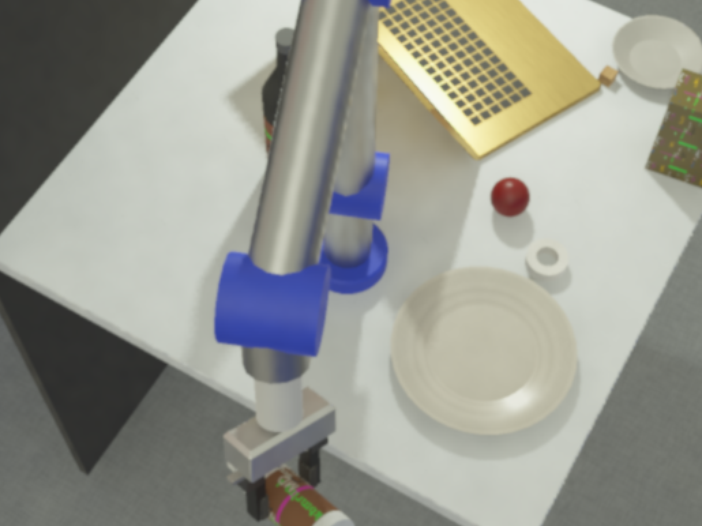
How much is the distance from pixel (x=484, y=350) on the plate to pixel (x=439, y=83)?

45 cm.

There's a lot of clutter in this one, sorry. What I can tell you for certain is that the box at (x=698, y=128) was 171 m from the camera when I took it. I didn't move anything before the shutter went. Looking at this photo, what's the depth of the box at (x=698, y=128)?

About 171 cm, going by the photo. Is 171 m a typo?

